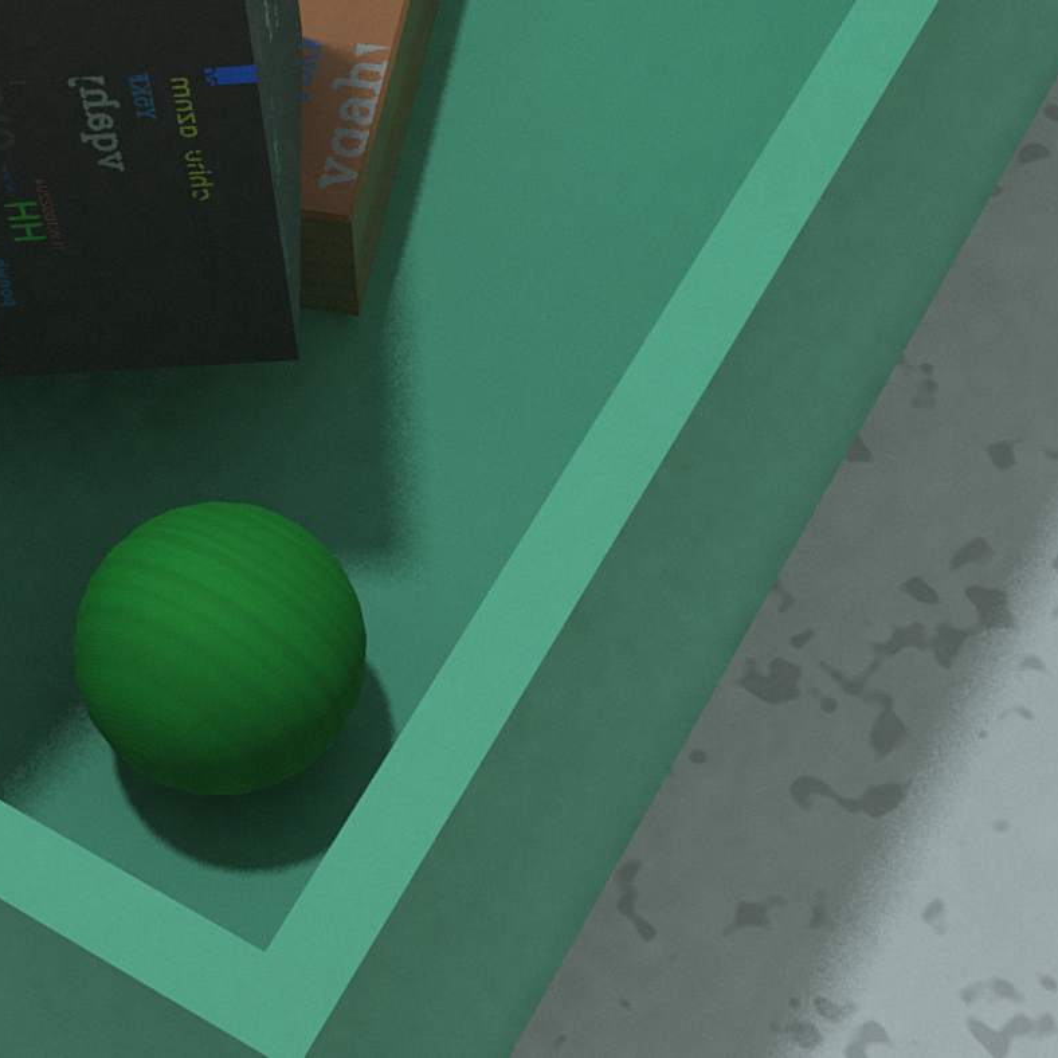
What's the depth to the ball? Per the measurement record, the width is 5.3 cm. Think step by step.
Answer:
Physical size = 5.3 cm (from the question)
Edges: (73, 647), (365, 647)
Apparent size = 365 − 73 = 292 px
Focal length ≈ 2150 px
Depth = focal length × physical size / apparent size = 2150 × 5.3 / 292 = 39.0 cm
